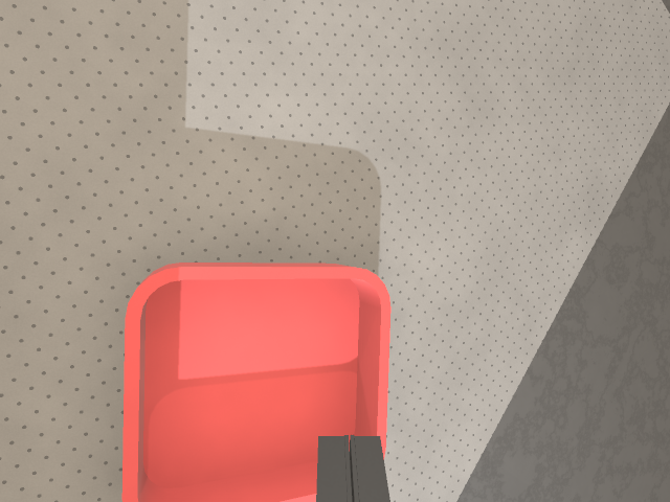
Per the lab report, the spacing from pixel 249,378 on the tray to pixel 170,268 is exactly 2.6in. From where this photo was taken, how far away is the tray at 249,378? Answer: 7in.
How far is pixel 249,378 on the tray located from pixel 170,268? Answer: 2.6in.
